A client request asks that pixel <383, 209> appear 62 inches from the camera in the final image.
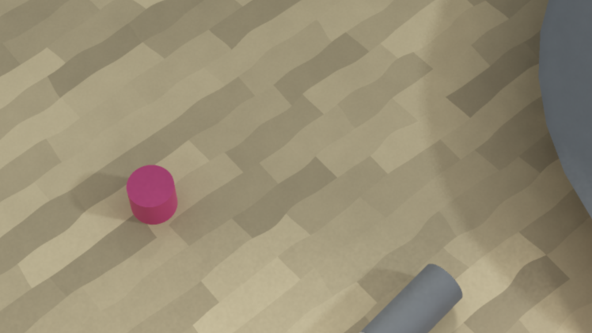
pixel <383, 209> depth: 16.9 inches.
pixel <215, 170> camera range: 17.2 inches.
